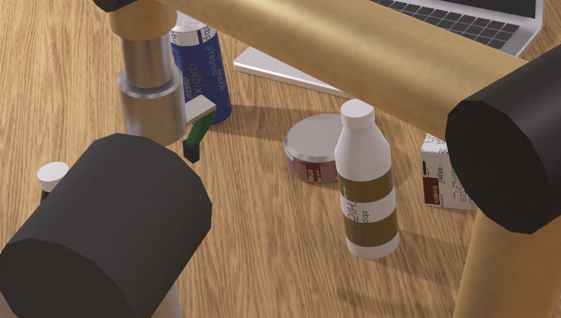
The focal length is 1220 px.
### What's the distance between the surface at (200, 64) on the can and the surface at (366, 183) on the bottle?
30 cm.

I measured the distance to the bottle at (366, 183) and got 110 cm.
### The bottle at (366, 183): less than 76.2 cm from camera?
No.

